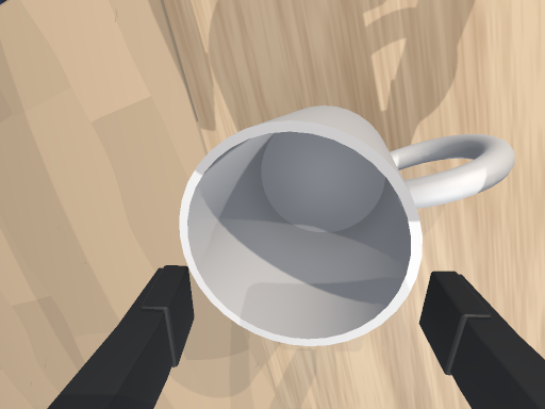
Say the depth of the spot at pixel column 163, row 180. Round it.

22 centimetres, roughly.

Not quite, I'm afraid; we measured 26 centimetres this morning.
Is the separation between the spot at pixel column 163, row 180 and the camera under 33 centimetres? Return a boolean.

True

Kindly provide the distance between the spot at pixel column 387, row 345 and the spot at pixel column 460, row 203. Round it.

I get 12 centimetres.

